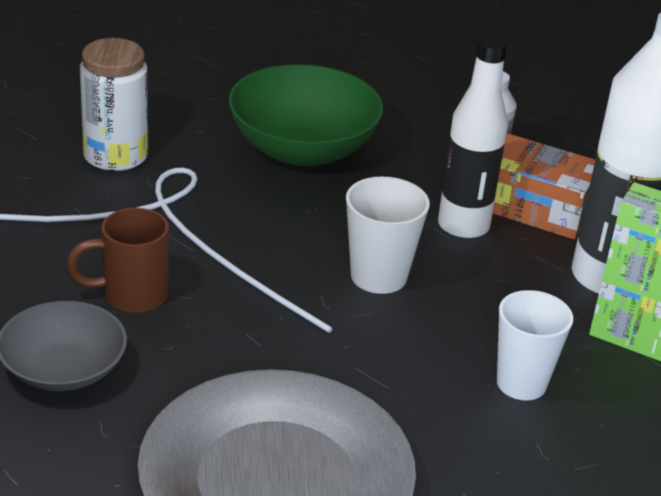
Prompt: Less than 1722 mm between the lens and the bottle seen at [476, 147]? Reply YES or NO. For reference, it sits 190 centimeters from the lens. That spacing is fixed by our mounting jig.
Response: NO

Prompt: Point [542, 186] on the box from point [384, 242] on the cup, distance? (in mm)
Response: 308 mm

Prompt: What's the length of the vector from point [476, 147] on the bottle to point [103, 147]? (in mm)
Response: 557 mm

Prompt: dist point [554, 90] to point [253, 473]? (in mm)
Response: 1065 mm

